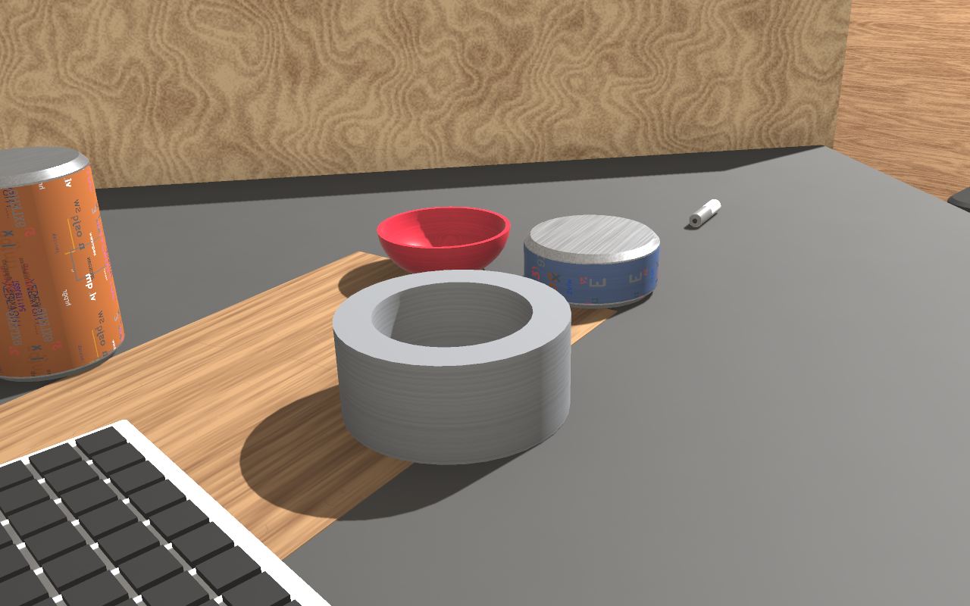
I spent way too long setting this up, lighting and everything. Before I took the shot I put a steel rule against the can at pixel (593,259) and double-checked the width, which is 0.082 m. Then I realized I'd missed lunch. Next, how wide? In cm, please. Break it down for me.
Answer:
True size = 8.2 cm, as given
There's nothing to calculate: the width is 8.2 cm.
